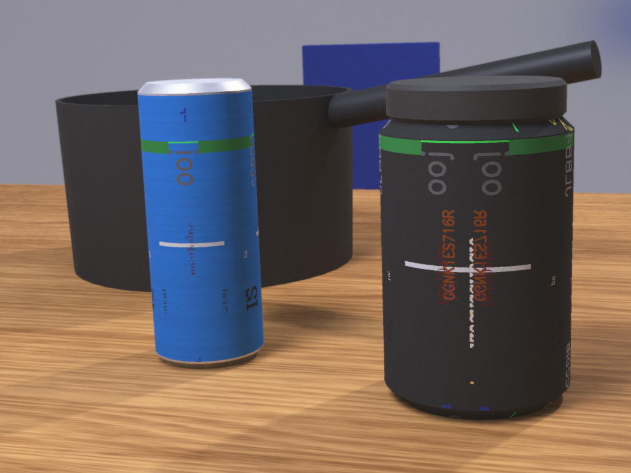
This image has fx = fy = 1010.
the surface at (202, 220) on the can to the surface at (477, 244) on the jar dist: 13.8 cm
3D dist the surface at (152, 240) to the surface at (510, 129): 18.4 cm
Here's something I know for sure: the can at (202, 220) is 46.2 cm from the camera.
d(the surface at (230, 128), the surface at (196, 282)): 7.2 cm
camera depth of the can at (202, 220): 46.2 cm
